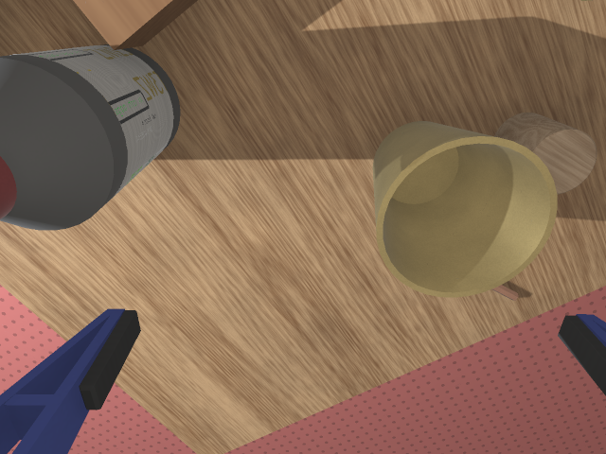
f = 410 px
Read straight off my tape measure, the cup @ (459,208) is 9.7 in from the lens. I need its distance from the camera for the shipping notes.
9.7 in.
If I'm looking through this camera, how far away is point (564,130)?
Around 8.1 in.
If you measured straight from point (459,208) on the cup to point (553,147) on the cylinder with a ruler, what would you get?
Around 2.3 in.
